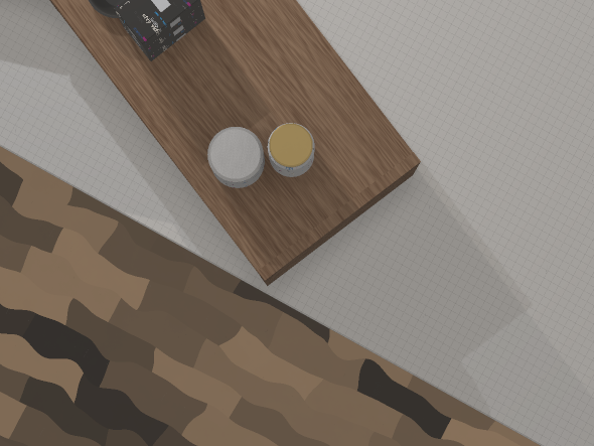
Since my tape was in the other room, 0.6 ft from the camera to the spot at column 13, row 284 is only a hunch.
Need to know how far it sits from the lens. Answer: About 13.7 ft
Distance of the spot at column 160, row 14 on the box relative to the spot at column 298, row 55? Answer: About 0.8 ft
